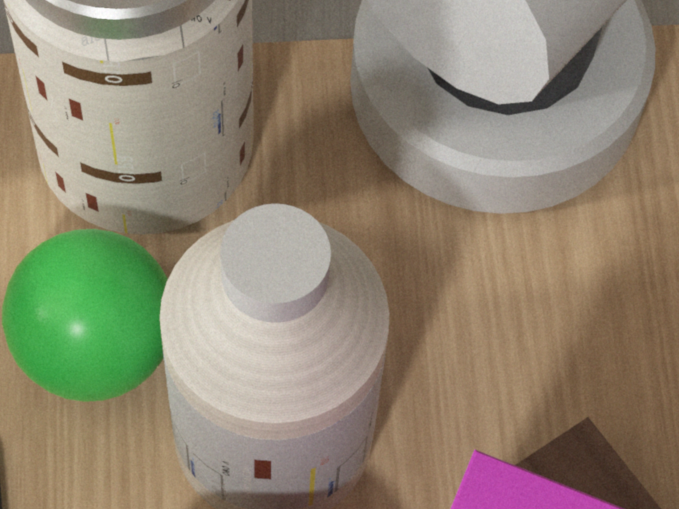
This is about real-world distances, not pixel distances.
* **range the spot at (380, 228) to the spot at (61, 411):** 129 mm
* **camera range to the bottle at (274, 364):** 530 mm
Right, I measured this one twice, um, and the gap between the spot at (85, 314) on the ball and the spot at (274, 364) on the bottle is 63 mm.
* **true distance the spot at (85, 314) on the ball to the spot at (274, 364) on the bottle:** 63 mm
